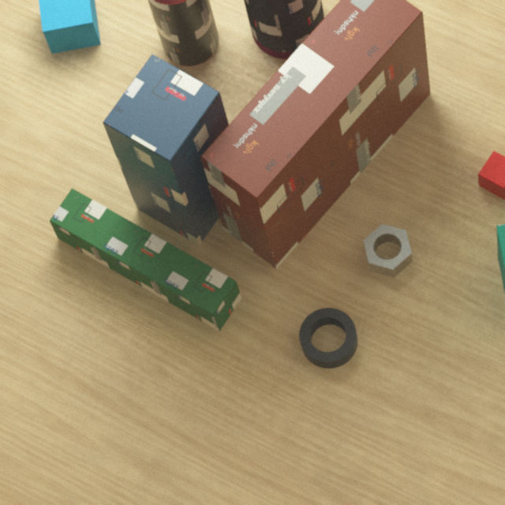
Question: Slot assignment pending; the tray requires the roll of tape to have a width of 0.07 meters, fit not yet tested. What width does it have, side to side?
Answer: Close to 0.05 meters.

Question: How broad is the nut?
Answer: Approximately 0.04 meters.

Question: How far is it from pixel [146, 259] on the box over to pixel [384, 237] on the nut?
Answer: Approximately 0.21 meters.

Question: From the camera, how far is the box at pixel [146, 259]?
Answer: About 2.16 meters.

